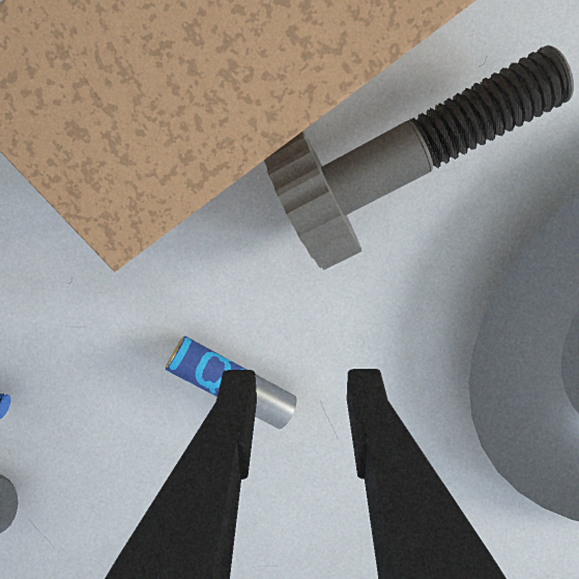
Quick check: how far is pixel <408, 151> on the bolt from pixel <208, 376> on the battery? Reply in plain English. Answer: Roughly 102 millimetres in a straight line.
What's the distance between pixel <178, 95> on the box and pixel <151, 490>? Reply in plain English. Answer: Estimated: 181 millimetres.
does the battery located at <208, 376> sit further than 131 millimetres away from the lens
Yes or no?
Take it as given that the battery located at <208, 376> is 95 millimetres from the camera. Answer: no
